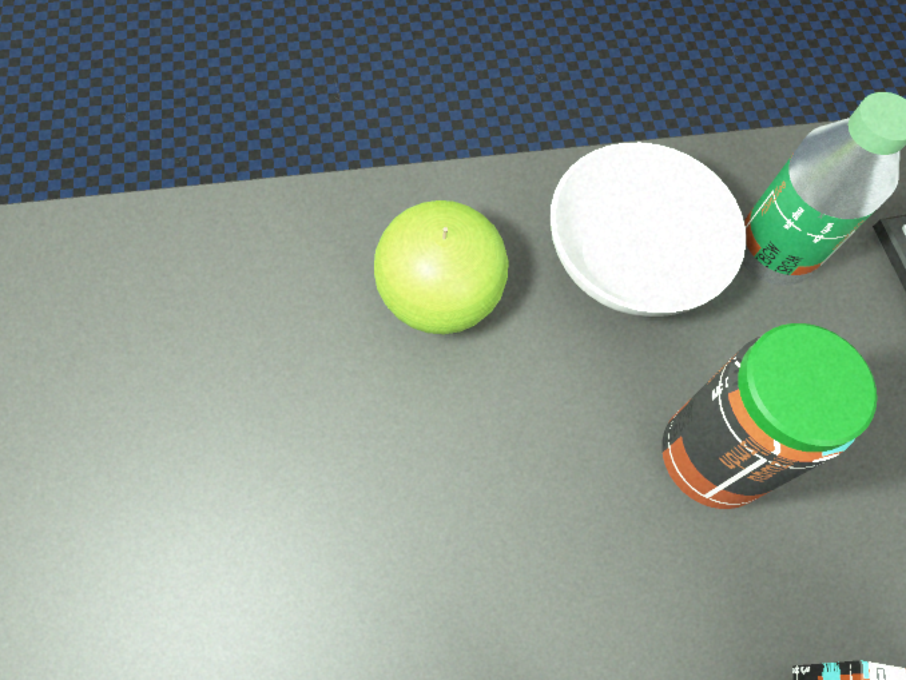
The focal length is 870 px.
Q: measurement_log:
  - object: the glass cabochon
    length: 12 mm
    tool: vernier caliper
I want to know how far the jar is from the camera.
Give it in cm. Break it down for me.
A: Actual size ~ 6.0 cm
Opposite edges: (733, 356), (799, 474)
Size in pixels = sqrt((799 - 733)**2 + (474 - 356)**2) = 135 px
Distance = focal length * actual size / size in pixels = 870 * 6.0 / 135 = 38.7 cm
